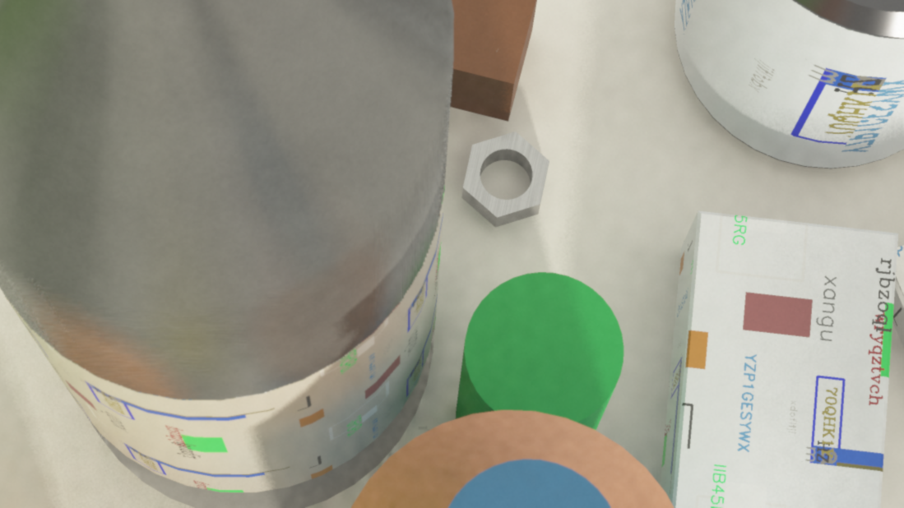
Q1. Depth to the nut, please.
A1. About 62.8 cm.

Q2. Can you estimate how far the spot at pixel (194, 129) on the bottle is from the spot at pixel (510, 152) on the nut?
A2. About 27.4 cm.

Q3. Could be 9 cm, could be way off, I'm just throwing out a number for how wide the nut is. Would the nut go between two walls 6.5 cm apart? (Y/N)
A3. Y.

